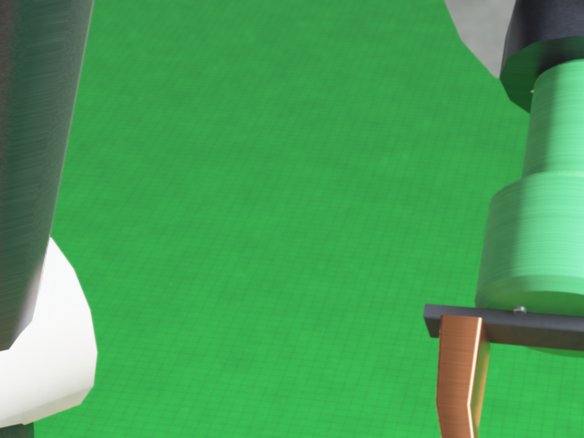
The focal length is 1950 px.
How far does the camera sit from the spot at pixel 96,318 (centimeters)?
270.7cm, roughly.
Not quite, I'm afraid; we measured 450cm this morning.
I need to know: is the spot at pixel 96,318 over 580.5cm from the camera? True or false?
false
